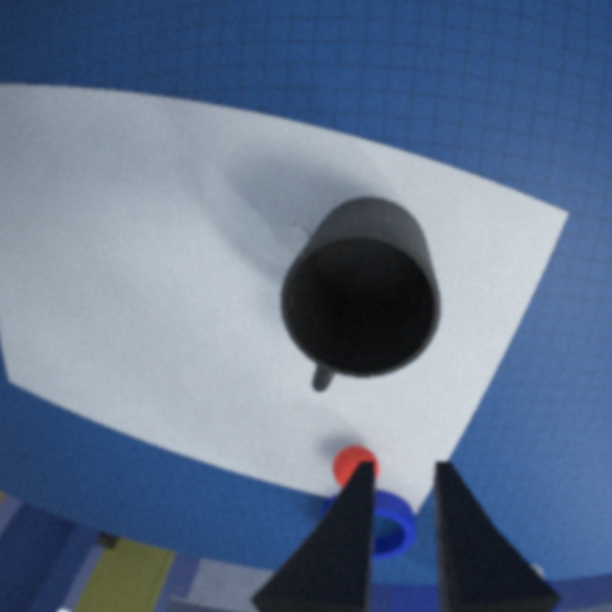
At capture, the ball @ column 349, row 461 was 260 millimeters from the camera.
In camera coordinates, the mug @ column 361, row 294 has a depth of 232 millimeters.
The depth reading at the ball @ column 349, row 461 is 260 millimeters.
